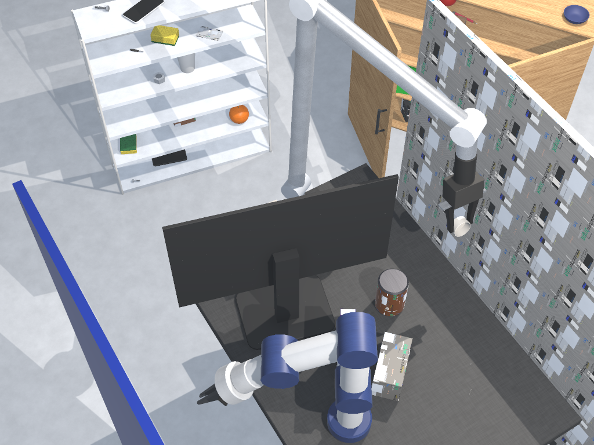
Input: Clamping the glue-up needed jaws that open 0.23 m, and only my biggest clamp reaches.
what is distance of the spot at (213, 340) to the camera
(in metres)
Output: Around 3.16 m
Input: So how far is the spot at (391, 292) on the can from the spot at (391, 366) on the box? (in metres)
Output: Around 0.18 m
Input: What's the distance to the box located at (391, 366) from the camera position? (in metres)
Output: Around 2.01 m
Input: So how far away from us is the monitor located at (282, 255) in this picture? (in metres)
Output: Around 1.94 m
